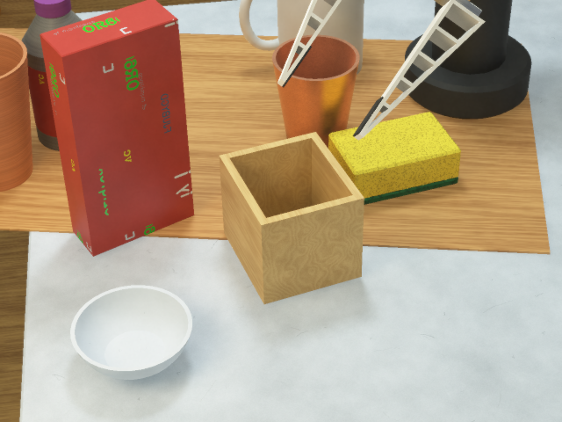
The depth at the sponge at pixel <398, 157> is 38 inches.
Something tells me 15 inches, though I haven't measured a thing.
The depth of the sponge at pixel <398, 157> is 38 inches.
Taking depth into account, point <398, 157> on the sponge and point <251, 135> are 6 inches apart.
